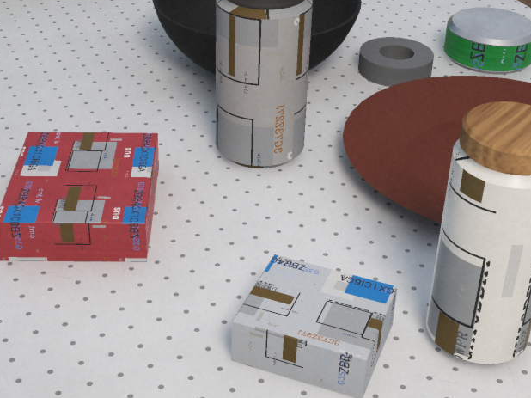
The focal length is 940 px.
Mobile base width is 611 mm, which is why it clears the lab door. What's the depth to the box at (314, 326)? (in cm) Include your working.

Real span ~ 8.2 cm
Edges: (244, 302), (383, 344)
Span in the image = sqrt((383 - 244)**2 + (344 - 302)**2) = 145 px
Depth = focal length * real span / span in the image = 940 * 8.2 / 145 = 53.2 cm
